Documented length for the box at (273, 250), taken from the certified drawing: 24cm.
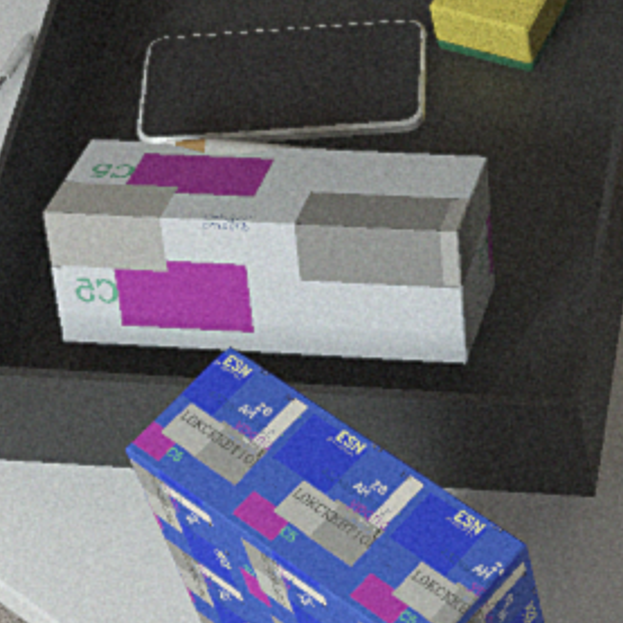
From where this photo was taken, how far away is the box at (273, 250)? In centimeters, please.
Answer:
144cm
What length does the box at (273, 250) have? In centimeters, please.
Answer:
24cm
